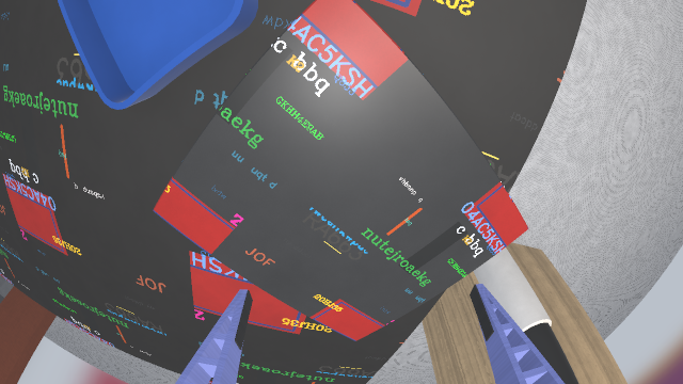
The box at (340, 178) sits 158 mm from the camera.
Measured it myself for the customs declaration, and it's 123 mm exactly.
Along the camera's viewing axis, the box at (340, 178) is 123 mm out.
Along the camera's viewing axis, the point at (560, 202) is 1017 mm out.
